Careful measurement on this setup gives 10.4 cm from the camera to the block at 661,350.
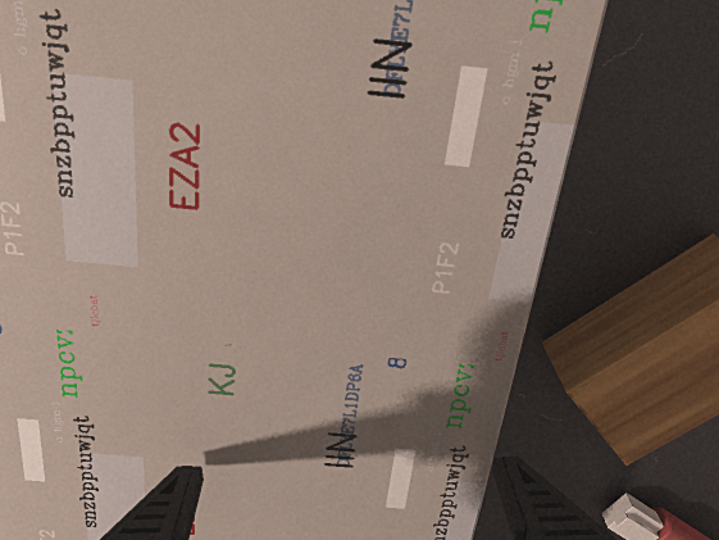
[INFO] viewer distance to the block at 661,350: 10.4 cm
